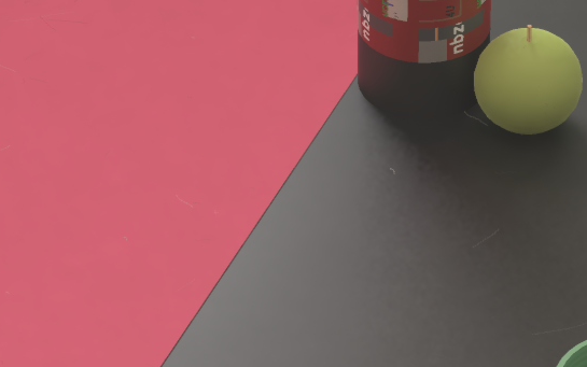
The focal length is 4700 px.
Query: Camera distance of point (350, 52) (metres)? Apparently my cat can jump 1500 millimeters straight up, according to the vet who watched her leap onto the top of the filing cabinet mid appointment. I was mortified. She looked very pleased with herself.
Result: That's 4.11 metres.
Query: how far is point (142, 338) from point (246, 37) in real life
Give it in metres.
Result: About 0.42 metres, straight-line.
